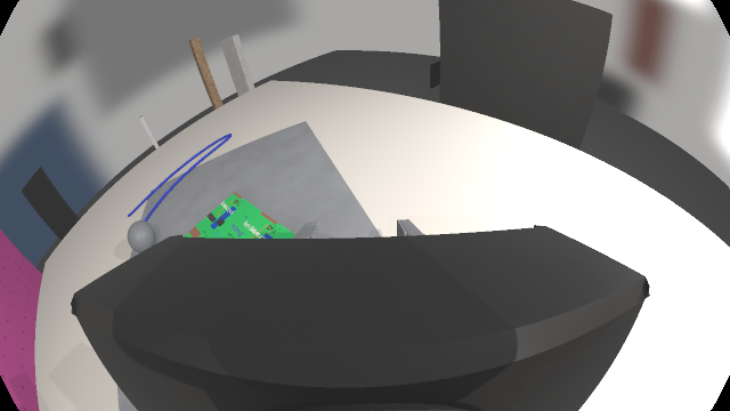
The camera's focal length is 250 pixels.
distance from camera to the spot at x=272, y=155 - 35 centimeters
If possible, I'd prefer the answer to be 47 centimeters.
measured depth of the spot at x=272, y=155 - 35 centimeters
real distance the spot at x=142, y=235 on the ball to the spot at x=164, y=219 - 7 centimeters
